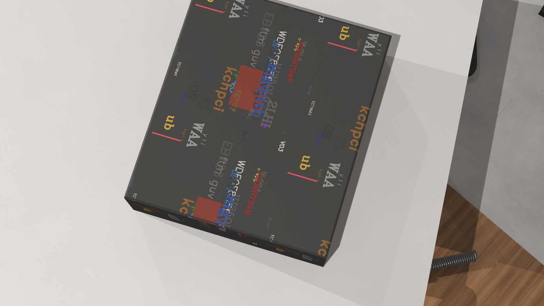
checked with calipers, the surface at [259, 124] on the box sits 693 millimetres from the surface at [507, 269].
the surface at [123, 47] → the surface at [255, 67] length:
80 millimetres
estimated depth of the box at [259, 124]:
482 millimetres
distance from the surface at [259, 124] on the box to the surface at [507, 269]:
693 millimetres
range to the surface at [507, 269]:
1110 millimetres
